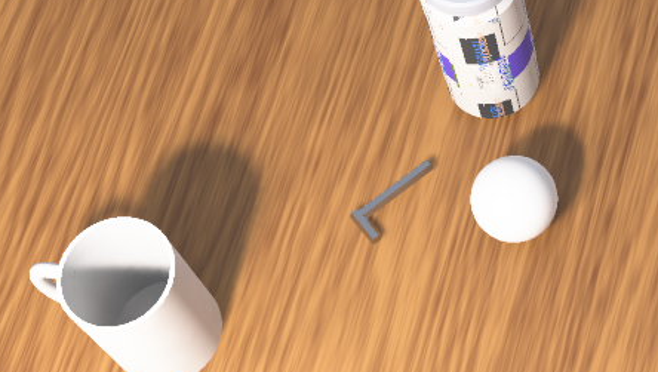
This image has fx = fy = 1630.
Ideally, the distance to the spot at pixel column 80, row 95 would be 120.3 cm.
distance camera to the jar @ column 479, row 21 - 99.8 cm
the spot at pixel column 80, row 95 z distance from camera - 119.6 cm
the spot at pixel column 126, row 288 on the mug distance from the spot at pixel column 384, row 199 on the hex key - 18.3 cm
